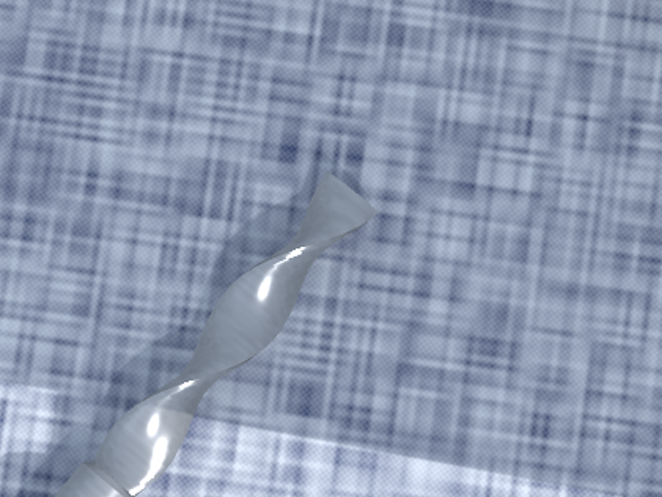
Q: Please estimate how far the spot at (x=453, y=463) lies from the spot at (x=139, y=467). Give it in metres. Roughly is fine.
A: The spot at (x=453, y=463) and the spot at (x=139, y=467) are 0.04 m apart.
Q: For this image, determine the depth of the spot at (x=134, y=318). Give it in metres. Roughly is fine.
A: The spot at (x=134, y=318) sits 0.35 m from the camera.
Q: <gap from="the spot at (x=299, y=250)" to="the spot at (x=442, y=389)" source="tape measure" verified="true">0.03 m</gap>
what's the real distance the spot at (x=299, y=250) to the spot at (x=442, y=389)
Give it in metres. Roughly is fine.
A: The direct distance between the spot at (x=299, y=250) and the spot at (x=442, y=389) works out to 0.03 m.
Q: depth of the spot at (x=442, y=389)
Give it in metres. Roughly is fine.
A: The distance between the lens and the spot at (x=442, y=389) is 0.38 m.
